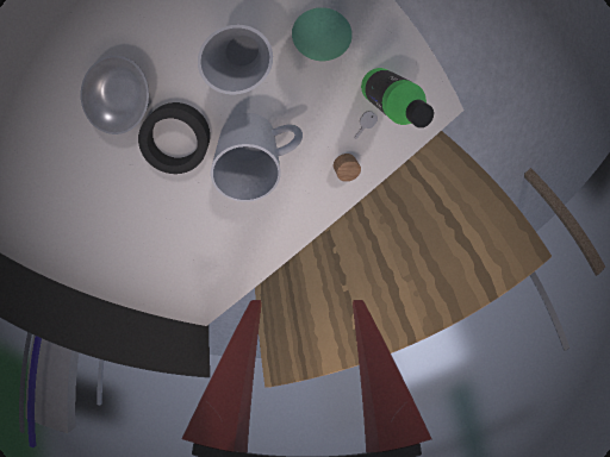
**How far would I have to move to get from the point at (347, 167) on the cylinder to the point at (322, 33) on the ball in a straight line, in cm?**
approx. 21.3 cm

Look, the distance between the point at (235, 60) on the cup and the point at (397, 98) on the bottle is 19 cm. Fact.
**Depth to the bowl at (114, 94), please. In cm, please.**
approx. 19.9 cm

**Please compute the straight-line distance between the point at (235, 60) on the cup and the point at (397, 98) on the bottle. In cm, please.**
19 cm

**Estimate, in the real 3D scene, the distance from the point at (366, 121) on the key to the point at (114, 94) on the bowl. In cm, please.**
approx. 35.9 cm

